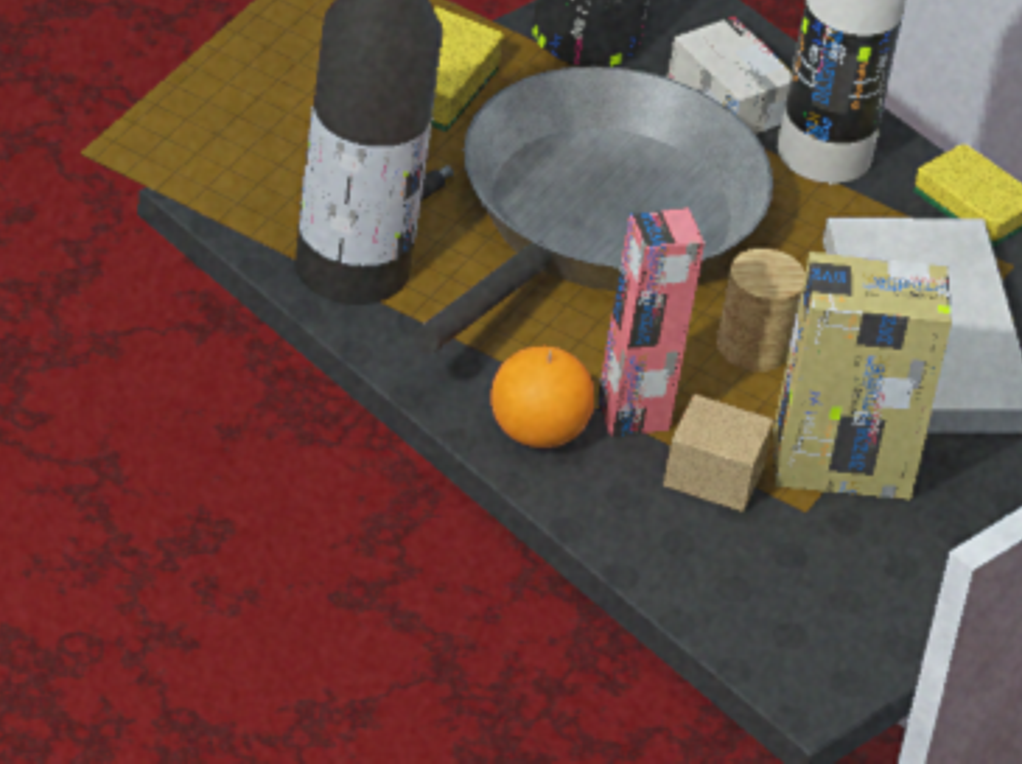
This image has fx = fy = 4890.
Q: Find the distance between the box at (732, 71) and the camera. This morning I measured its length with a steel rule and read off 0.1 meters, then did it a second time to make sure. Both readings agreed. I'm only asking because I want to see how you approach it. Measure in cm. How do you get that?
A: Actual size ≈ 10.0 cm (given)
Edges: (684, 35), (784, 101)
Size in pixels = √((784 − 684)² + (101 − 35)²) = 120 px
Distance = focal length × actual size / size in pixels = 4890 × 10.0 / 120 = 407.5 cm
